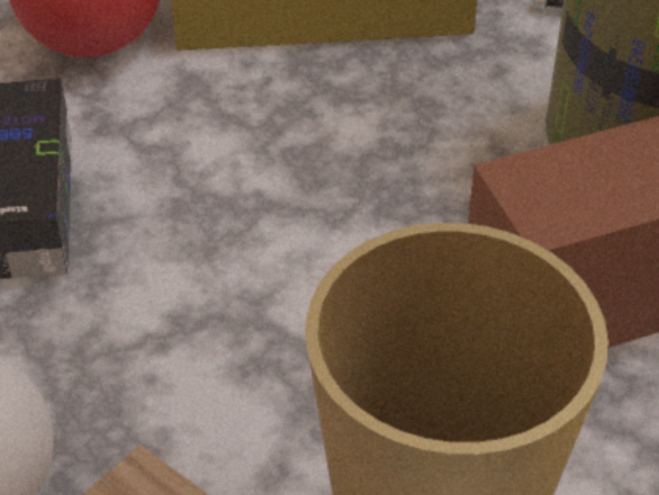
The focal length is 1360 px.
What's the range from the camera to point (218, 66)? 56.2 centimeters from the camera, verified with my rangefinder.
56.2 centimeters

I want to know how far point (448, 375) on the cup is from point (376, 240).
5.6 centimeters

